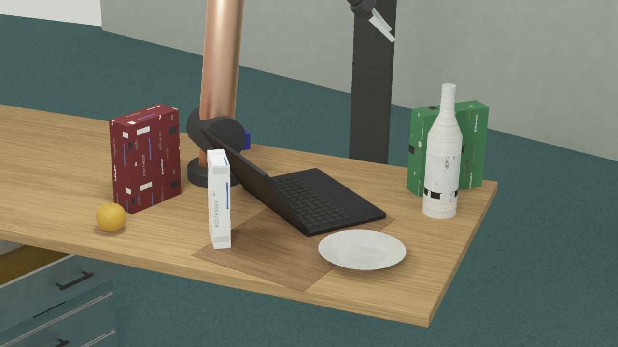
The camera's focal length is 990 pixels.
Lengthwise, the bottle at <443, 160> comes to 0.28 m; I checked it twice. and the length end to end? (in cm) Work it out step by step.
Physical size = 28.0 cm (as stated)
So the length is 28.0 cm.
